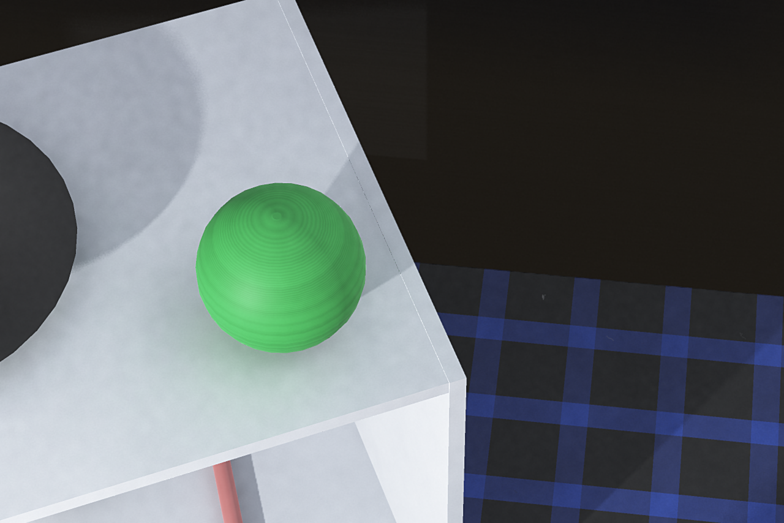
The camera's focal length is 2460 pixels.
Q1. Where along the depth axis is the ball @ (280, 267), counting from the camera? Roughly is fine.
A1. I'd estimate 37 inches.

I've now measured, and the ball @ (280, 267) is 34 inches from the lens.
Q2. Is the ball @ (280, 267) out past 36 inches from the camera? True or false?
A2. false

